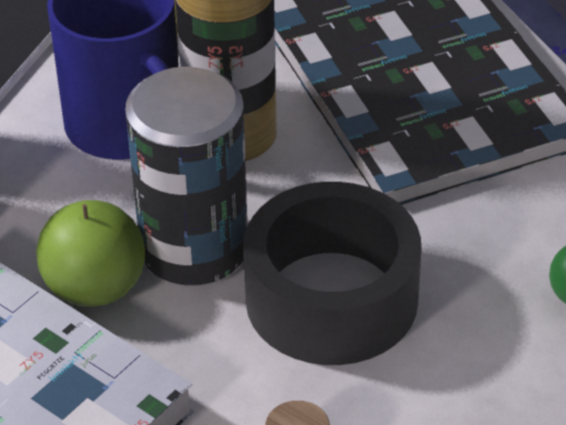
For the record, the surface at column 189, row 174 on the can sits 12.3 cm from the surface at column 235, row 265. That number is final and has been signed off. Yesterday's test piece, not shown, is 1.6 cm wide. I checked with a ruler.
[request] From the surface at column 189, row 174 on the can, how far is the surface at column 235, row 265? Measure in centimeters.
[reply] It's 12.3 cm, as stated.
